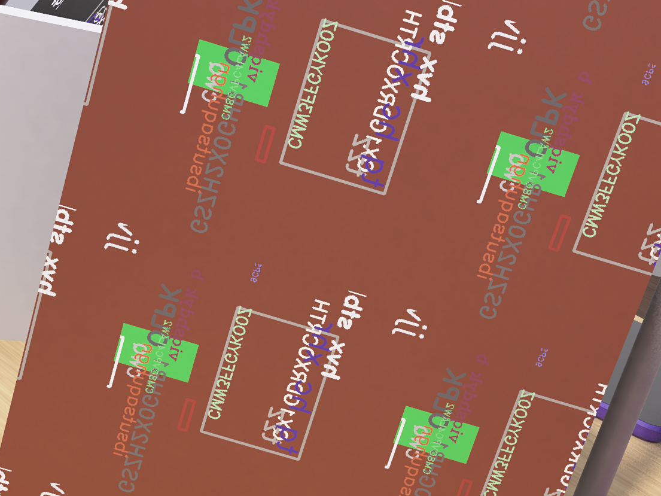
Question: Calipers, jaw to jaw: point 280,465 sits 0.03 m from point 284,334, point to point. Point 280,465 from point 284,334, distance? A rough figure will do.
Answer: 0.03 m

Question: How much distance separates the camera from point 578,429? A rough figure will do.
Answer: 0.26 m

